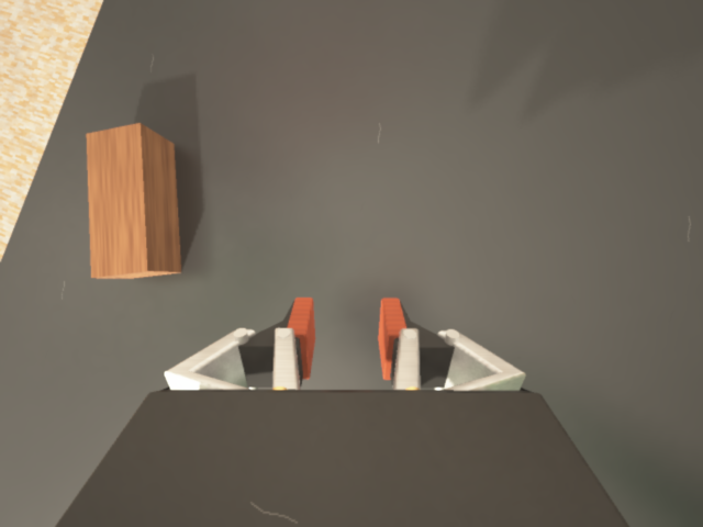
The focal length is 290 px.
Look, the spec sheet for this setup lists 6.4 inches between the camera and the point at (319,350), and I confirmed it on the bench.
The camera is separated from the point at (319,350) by 6.4 inches.
